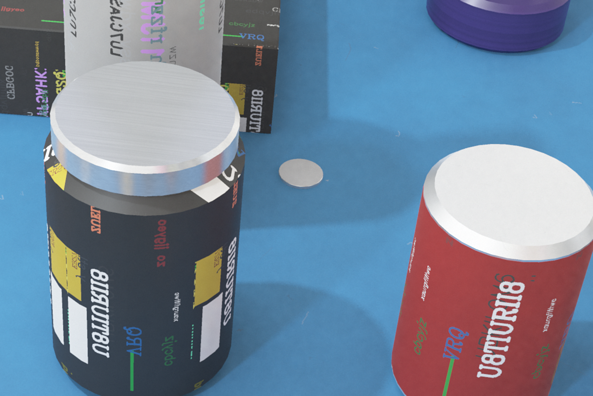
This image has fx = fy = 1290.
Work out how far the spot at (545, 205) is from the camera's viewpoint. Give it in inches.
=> 20.8 in
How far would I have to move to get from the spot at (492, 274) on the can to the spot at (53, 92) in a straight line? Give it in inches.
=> 12.1 in
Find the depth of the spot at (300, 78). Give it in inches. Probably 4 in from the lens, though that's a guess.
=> 30.7 in
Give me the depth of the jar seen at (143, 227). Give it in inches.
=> 19.7 in
